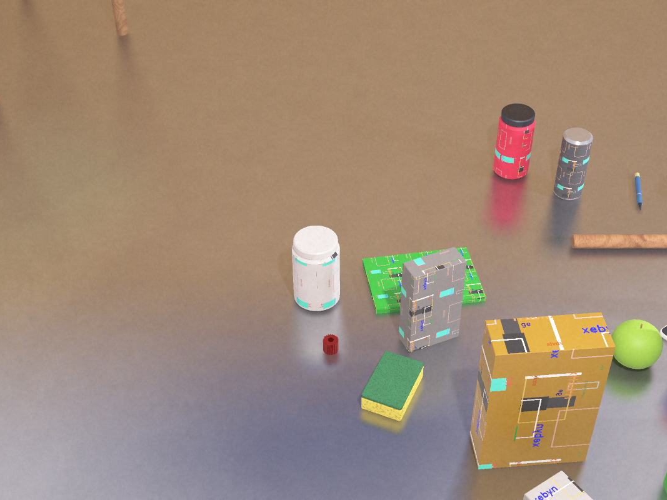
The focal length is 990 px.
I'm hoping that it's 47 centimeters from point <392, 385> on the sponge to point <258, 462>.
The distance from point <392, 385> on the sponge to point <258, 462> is 23 centimeters.
